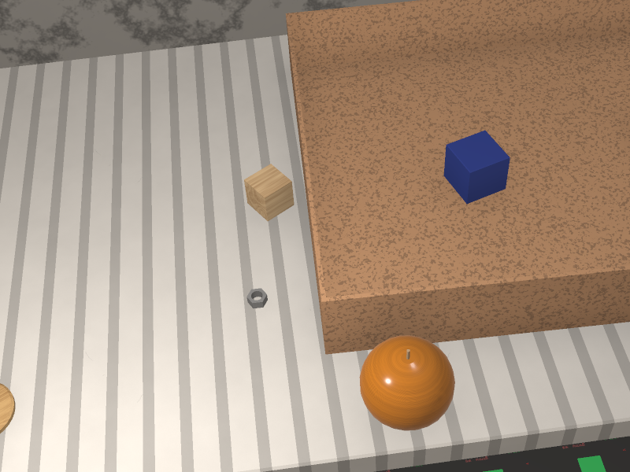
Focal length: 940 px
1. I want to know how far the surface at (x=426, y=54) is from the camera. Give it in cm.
107.8
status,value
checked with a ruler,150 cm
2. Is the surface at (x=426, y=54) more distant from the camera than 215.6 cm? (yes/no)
no
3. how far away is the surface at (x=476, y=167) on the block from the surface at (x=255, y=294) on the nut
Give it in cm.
33.6
